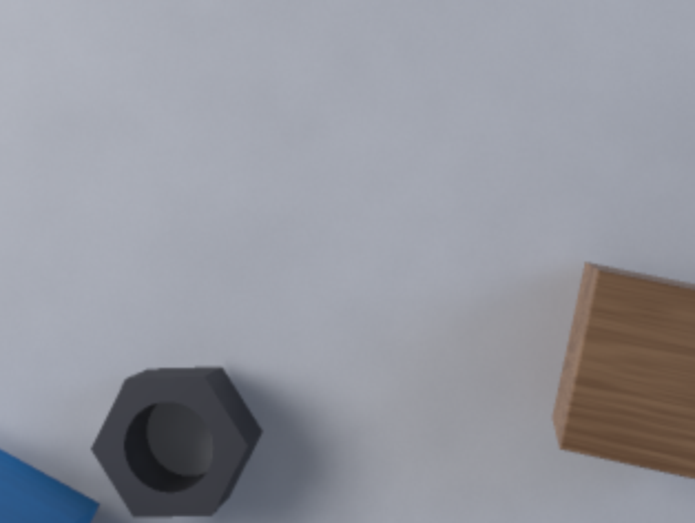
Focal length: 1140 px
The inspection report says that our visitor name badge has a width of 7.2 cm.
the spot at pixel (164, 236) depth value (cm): 27.6
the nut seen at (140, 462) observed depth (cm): 26.9
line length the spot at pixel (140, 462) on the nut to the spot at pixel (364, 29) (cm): 11.4
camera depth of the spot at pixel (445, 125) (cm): 26.6
